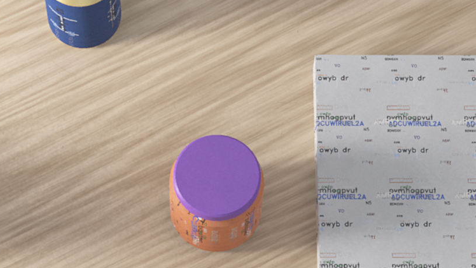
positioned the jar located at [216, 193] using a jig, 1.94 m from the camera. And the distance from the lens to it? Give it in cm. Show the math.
Depth = 194.0 cm (as stated)
No estimate is needed, so the answer is 194.0 cm.
